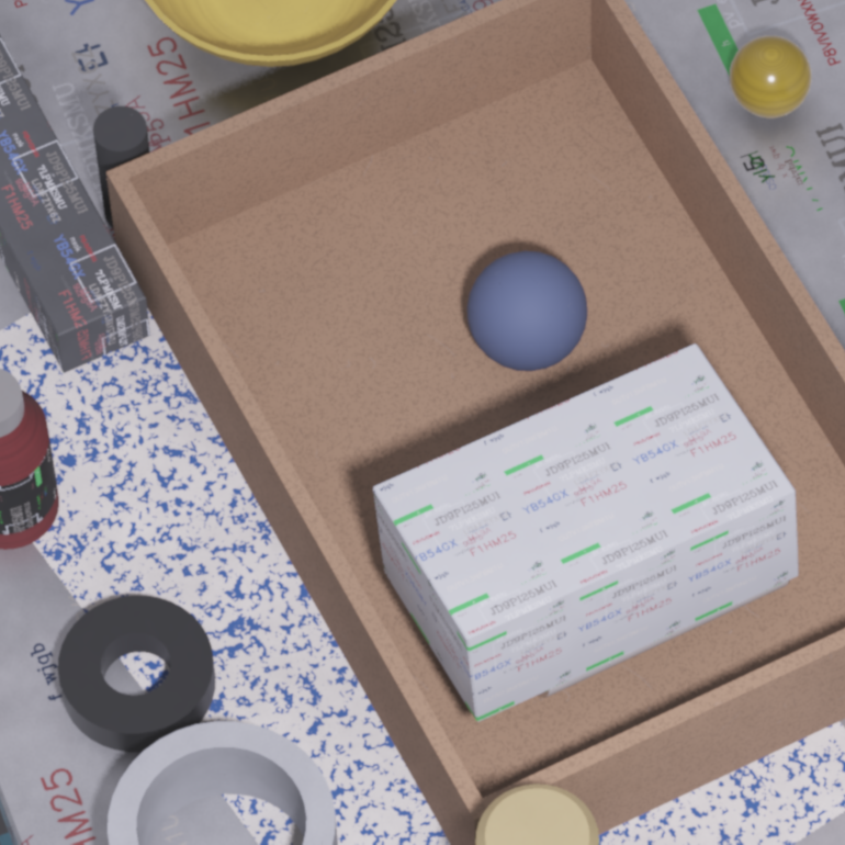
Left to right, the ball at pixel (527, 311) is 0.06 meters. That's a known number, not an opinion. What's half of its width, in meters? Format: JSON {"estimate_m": 0.03}
